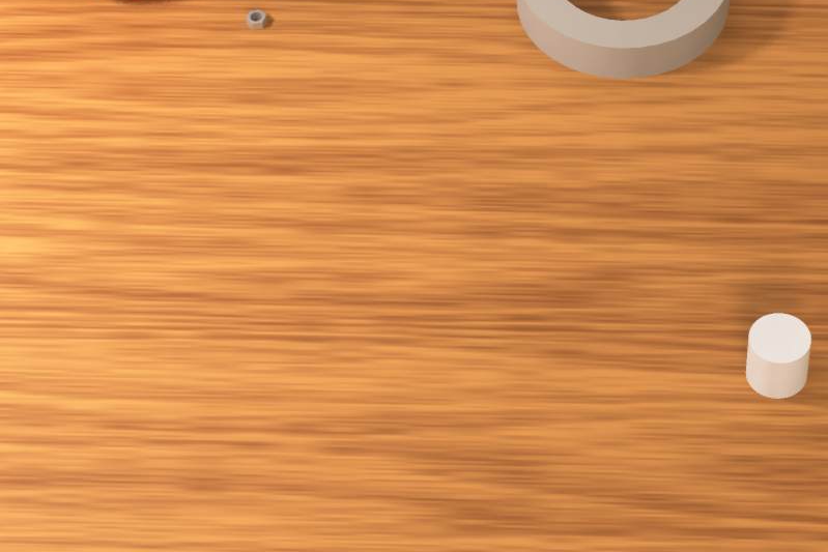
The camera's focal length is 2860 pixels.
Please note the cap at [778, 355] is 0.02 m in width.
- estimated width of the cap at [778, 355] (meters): 0.02
